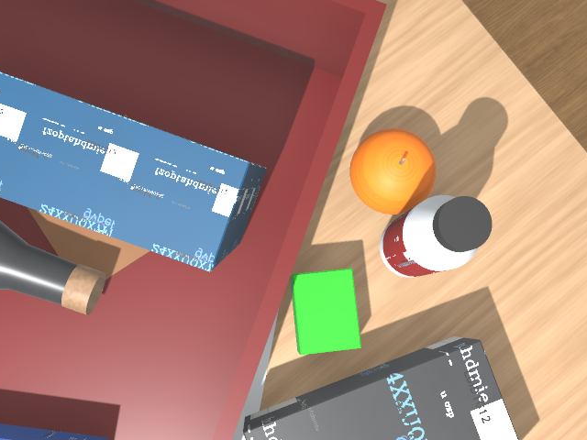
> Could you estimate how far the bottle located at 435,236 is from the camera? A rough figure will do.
39 cm.
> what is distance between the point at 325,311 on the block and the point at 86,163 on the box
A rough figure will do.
19 cm.
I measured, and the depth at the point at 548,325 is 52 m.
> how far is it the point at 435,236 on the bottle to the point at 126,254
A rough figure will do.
23 cm.
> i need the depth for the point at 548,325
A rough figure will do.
That 52 m doesn't fit this picture. I'd estimate 52 cm.
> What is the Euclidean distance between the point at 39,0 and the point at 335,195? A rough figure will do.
26 cm.
